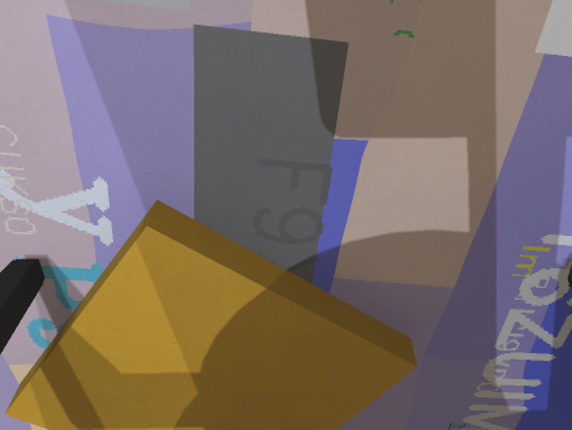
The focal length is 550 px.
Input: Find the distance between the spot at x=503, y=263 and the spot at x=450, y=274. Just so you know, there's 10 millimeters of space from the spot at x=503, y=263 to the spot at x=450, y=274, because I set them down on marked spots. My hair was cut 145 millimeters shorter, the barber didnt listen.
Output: 10 millimeters
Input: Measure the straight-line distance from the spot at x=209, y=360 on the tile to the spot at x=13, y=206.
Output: 43 millimeters
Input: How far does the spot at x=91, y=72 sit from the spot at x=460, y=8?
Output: 52 millimeters
